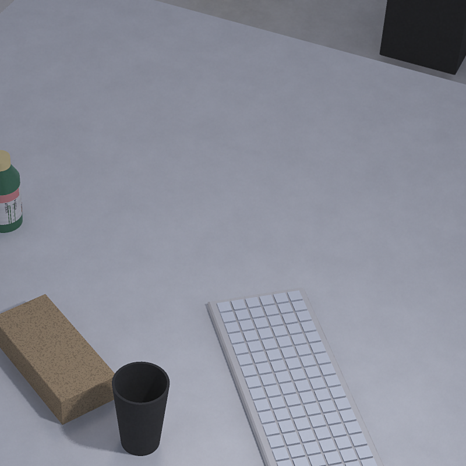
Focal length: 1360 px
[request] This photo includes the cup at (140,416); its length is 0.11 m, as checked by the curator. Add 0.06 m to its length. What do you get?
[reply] 0.17 m
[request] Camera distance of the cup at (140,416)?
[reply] Roughly 1.5 m
